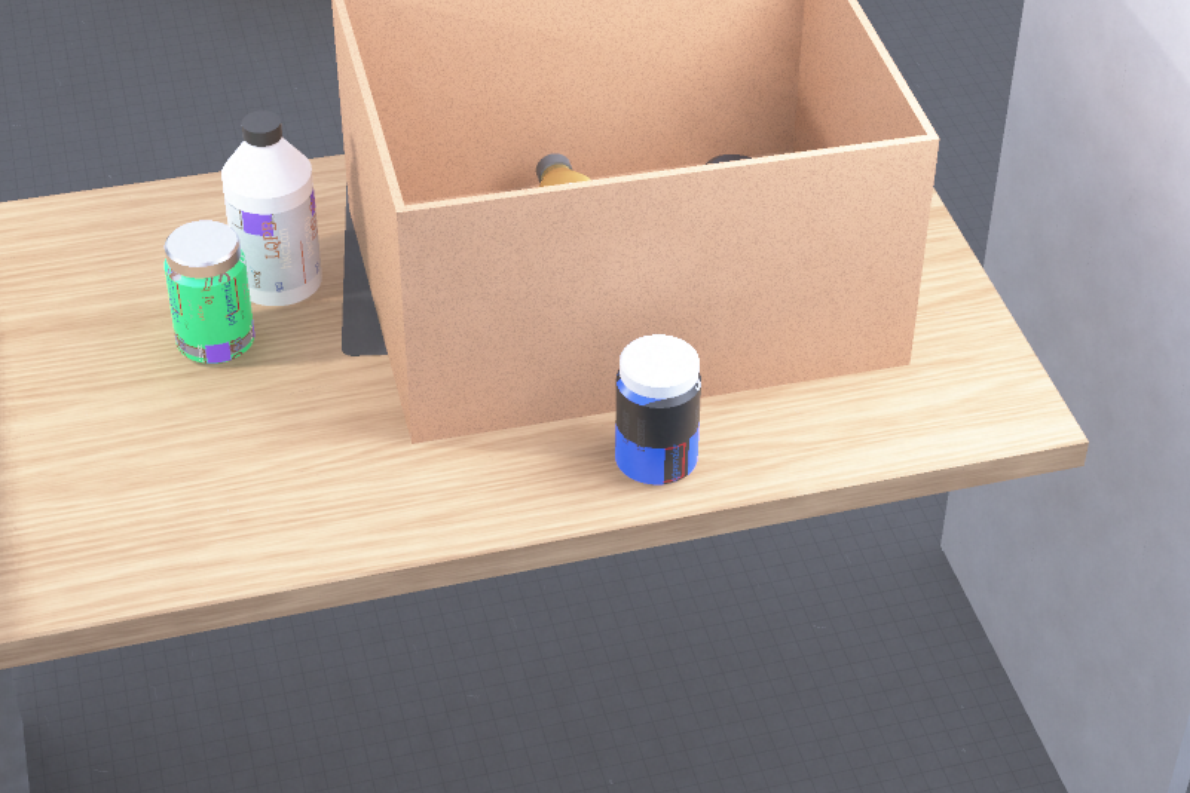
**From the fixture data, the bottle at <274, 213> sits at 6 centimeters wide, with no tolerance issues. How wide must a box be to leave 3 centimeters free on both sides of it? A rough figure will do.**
That would be 12 centimeters.

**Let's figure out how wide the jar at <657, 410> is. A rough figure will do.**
5 centimeters

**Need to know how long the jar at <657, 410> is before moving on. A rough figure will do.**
10 centimeters.

